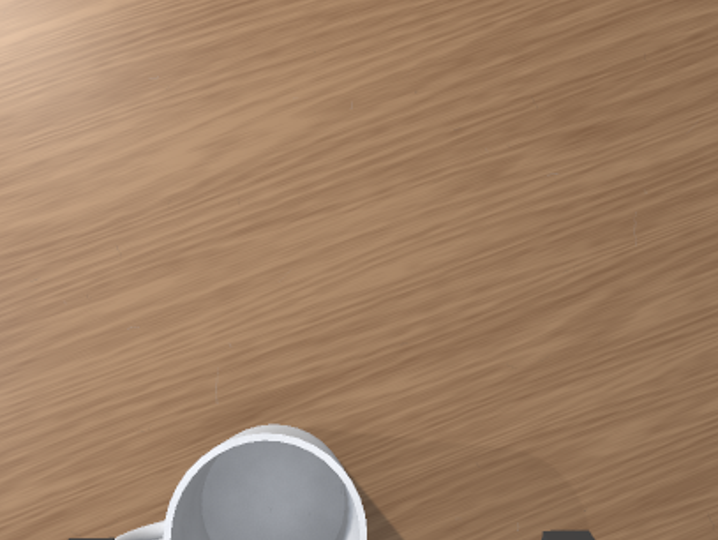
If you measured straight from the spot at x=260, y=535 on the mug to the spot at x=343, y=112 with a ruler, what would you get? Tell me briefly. About 245 millimetres.
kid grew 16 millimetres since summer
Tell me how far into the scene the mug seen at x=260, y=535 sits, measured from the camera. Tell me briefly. 347 millimetres, roughly.
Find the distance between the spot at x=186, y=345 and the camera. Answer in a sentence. Its depth is about 367 millimetres.
